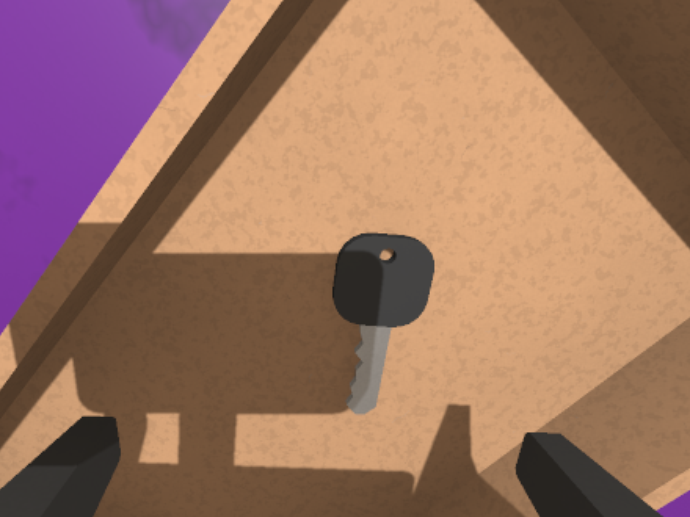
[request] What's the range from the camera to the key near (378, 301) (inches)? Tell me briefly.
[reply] About 4.2 inches.
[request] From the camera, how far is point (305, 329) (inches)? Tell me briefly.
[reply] Looks like 4.3 inches.
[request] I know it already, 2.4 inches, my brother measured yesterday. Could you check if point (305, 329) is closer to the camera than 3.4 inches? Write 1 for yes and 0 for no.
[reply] 1
